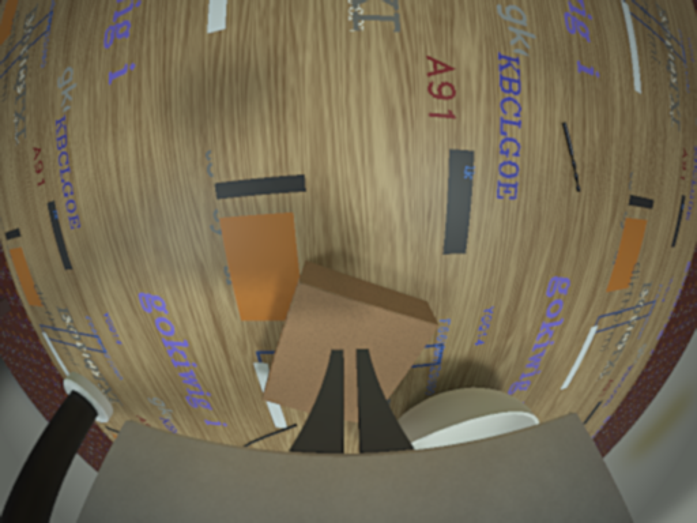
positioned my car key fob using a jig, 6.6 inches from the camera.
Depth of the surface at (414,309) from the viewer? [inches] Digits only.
7
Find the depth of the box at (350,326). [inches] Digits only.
6.6
